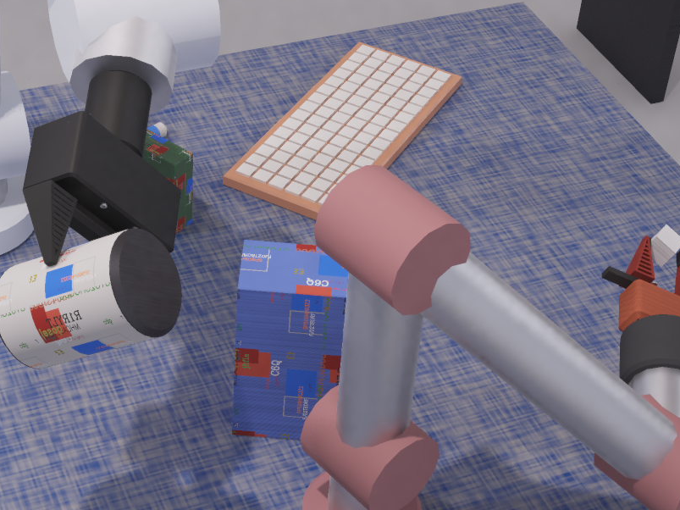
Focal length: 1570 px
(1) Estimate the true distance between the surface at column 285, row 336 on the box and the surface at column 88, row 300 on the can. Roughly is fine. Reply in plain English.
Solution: Just about 28 centimeters.
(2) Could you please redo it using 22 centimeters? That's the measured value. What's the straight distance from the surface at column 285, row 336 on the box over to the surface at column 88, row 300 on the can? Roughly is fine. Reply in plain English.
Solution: Based on your figure, 22 centimeters.
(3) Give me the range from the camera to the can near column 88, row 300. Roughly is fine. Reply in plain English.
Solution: 81 centimeters from the camera.
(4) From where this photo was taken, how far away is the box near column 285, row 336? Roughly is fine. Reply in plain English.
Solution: 101 centimeters.
